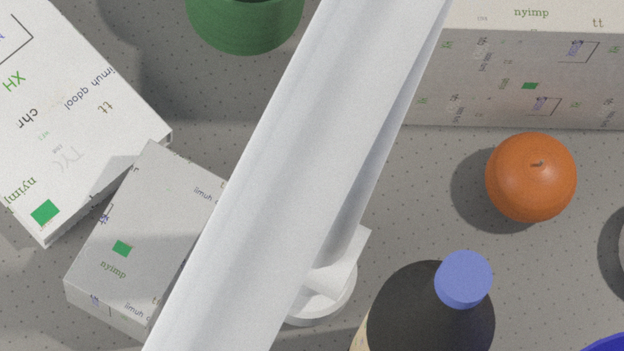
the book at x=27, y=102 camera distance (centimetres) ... 126
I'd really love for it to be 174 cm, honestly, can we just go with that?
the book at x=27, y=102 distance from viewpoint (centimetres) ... 126
